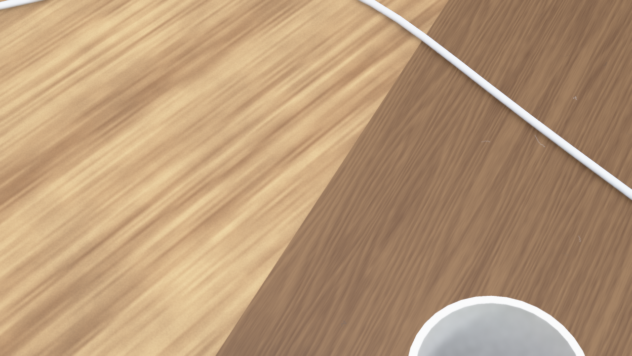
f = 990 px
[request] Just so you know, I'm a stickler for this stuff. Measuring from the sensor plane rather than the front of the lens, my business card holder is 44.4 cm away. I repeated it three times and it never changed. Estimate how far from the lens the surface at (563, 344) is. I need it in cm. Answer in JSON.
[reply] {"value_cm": 38.3}
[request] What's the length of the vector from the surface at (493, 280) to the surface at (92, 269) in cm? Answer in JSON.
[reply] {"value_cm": 20.8}
